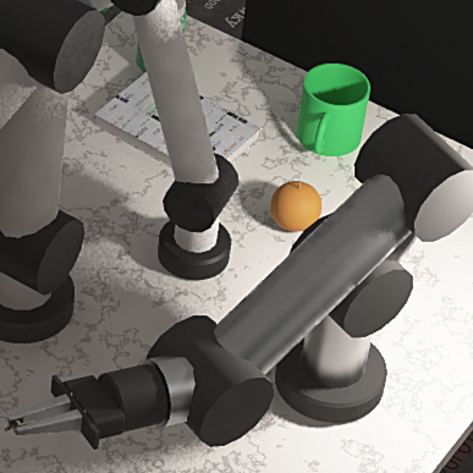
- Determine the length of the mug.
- Roughly 0.13 meters at its longest.
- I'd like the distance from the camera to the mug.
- 3.16 meters, roughly.
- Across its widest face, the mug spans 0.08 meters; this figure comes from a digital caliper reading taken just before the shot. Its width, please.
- The answer is 0.08 meters.
